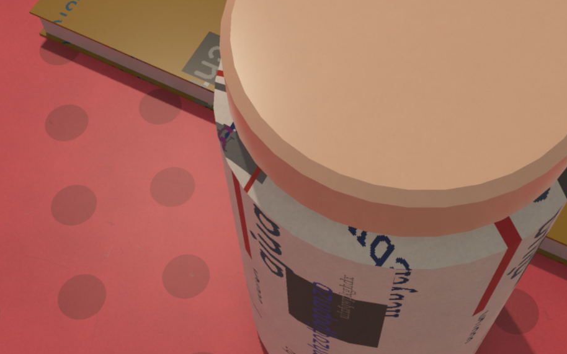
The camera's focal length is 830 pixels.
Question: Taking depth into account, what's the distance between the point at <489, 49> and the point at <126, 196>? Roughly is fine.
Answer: 0.16 metres

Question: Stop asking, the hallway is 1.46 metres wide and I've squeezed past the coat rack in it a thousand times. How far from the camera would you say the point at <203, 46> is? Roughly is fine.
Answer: 0.29 metres

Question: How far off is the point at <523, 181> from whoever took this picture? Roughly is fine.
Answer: 0.13 metres

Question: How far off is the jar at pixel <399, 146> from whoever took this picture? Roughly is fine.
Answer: 0.13 metres

